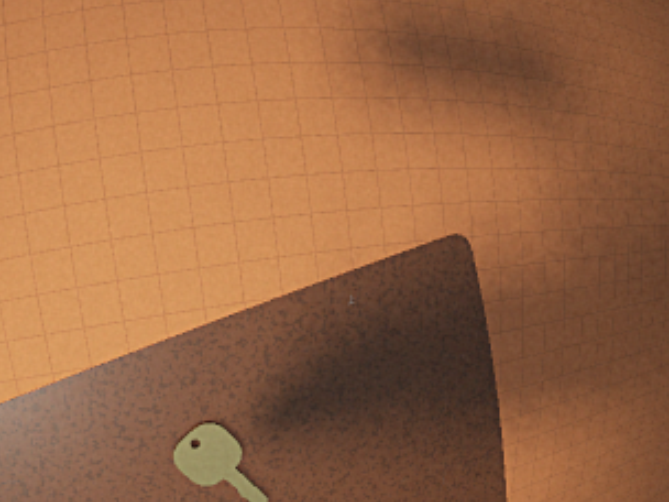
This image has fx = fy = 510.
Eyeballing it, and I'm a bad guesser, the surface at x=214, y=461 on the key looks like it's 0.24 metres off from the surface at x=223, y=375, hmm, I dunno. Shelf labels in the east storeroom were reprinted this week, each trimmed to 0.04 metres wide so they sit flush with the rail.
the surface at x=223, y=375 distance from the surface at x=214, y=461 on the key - 0.03 metres
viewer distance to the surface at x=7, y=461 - 0.15 metres
